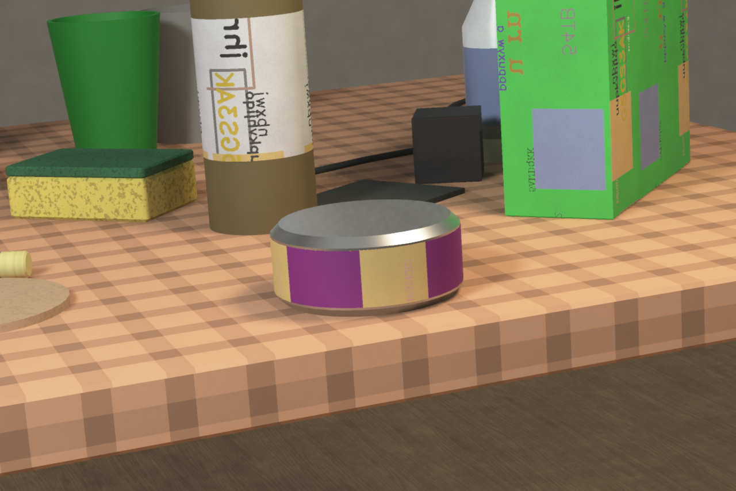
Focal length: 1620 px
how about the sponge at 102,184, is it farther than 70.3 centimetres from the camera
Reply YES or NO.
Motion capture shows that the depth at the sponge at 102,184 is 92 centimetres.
YES.
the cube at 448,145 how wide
4.2 centimetres
